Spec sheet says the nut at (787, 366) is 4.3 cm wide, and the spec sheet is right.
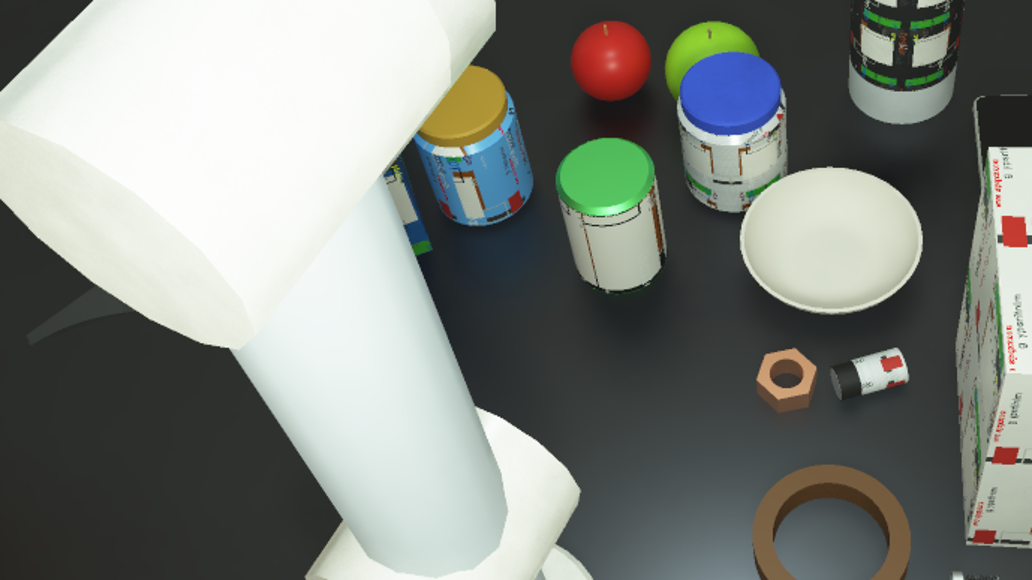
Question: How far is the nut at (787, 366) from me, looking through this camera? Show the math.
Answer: True size: about 4.3 cm (your figure)
Edges: (756, 386), (815, 374)
Apparent size = sqrt((815 - 756)^2 + (386 - 374)^2) = 60 px
Focal length: about 1290 px
Distance = focal length * true size / apparent size = 1290 * 4.3 / 60 = 92.5 cm
